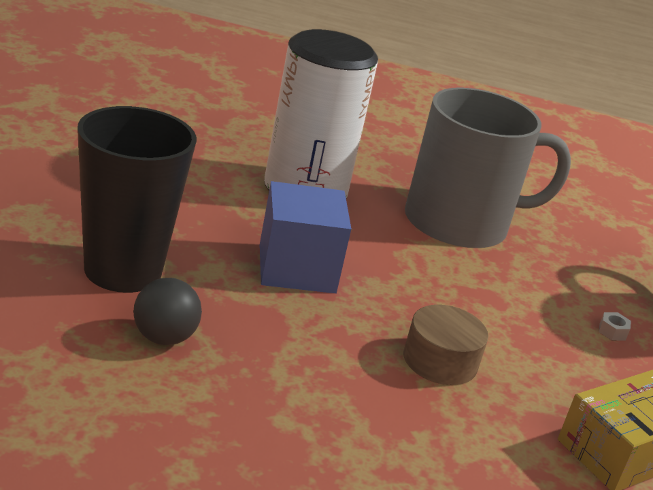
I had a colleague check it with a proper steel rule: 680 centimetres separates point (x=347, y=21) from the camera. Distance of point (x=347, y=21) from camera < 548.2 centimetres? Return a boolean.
false
